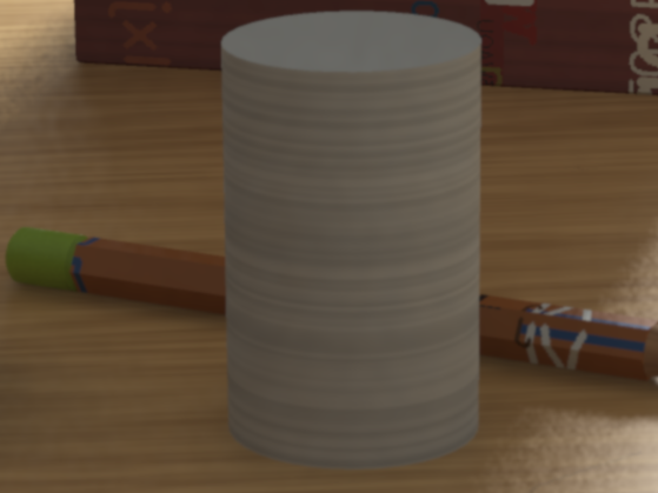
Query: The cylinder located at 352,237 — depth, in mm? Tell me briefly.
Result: 449 mm, roughly.
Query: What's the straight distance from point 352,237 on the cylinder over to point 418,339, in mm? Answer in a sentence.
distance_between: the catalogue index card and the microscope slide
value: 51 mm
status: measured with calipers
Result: It's about 19 mm.
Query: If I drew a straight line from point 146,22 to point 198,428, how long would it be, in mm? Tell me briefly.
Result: Somewhere around 232 mm.
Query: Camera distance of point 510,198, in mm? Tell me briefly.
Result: Roughly 595 mm.
